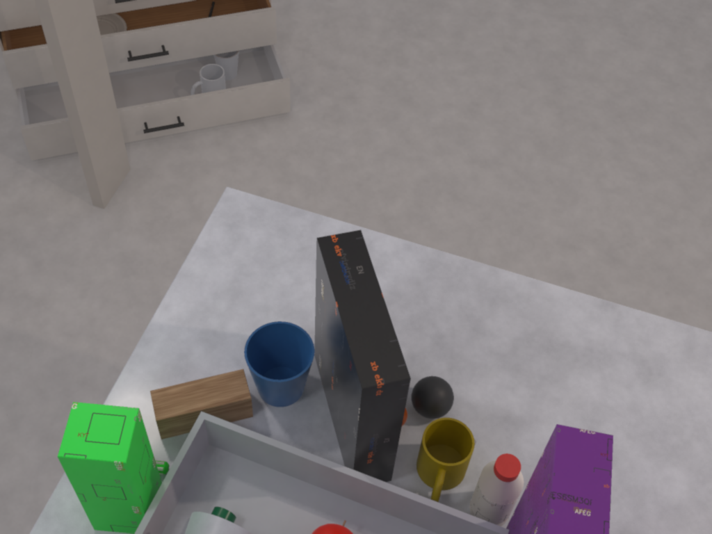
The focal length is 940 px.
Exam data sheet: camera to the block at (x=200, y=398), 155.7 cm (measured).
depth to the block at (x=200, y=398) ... 155.7 cm
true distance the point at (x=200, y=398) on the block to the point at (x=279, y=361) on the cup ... 16.9 cm
